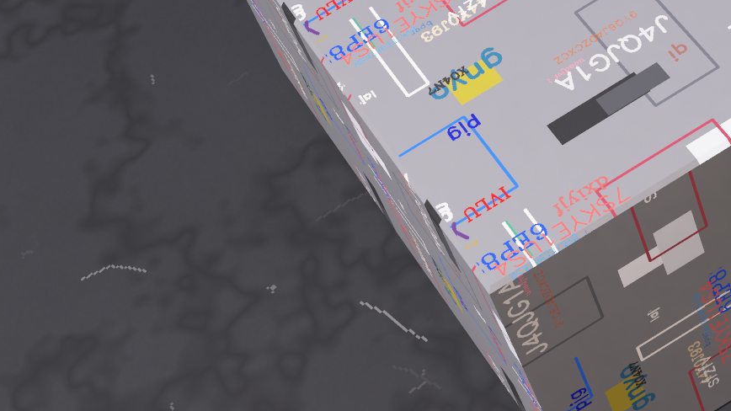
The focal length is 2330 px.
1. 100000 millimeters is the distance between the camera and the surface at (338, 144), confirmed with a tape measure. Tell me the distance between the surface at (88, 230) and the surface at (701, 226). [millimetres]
157 millimeters
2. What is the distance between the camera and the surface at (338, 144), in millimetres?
About 472 millimeters, going by the photo. Is 100000 millimeters a typo?
